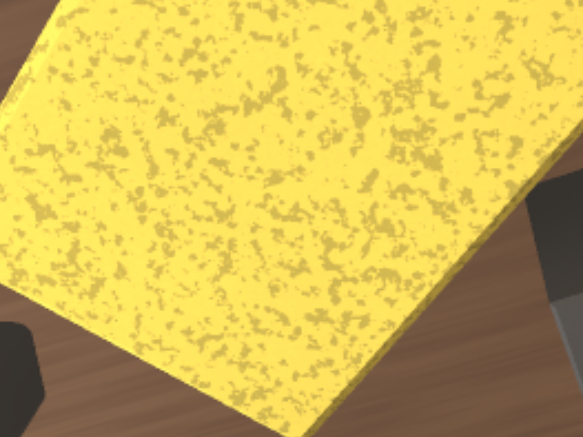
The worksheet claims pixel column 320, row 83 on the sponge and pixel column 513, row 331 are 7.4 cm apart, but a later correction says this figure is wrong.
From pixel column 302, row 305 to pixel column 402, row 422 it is 4.9 cm.
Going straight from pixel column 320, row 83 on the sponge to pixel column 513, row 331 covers 6.4 cm.
